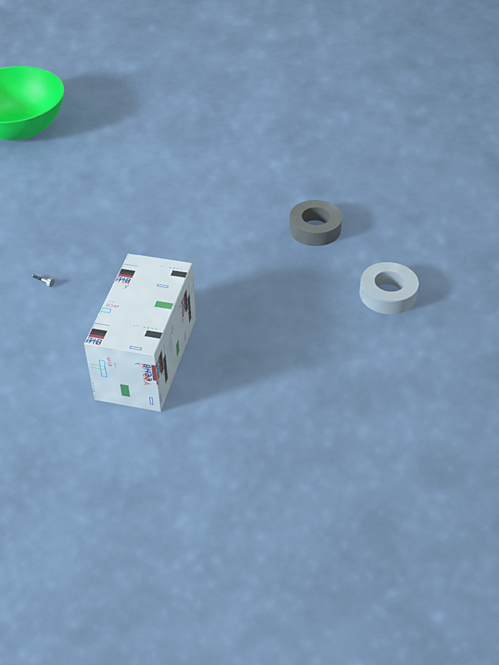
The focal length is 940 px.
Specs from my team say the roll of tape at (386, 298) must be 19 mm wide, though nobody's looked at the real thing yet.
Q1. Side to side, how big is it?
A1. 59 mm

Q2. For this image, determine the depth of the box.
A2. 847 mm

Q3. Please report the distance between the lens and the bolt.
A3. 998 mm

